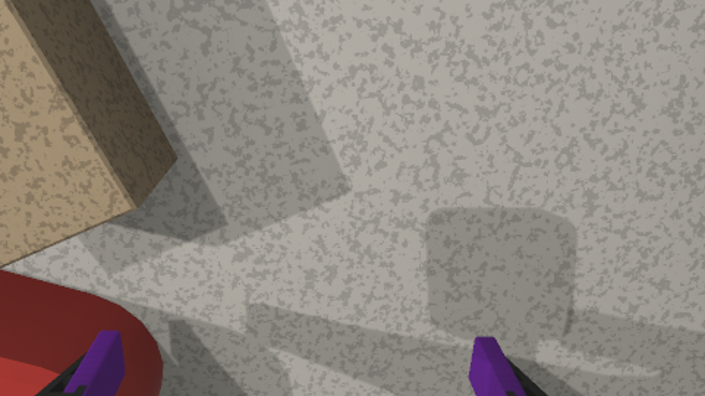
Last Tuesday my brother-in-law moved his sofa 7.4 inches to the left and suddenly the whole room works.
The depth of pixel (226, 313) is 6.6 inches.
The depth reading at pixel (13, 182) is 4.2 inches.
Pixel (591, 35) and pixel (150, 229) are 5.4 inches apart.
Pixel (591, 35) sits 5.7 inches from the camera.
